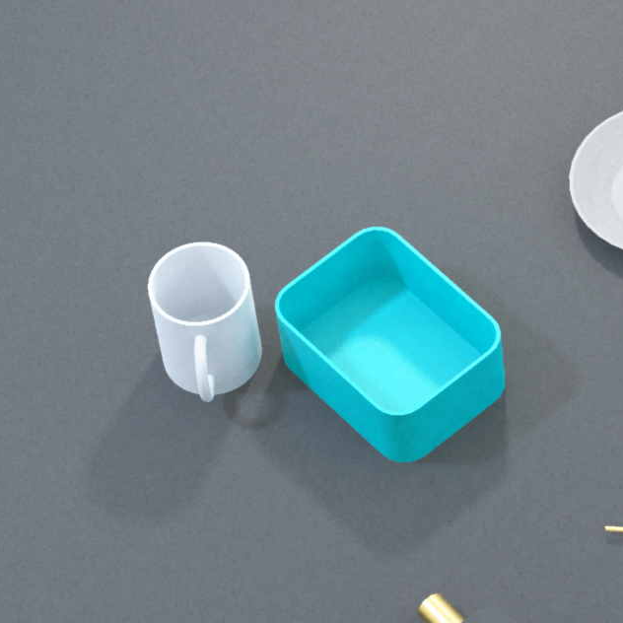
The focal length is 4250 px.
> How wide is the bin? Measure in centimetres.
20 cm
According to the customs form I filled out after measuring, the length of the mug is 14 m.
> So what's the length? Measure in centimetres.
It looks closer to 14 cm, so I'd double-check that 14 m.
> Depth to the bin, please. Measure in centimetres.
383 cm
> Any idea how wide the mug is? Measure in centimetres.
9 cm
